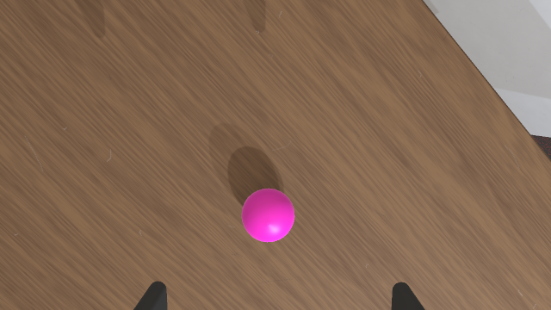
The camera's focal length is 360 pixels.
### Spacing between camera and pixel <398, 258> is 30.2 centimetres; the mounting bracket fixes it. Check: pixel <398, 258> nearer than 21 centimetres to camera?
nope

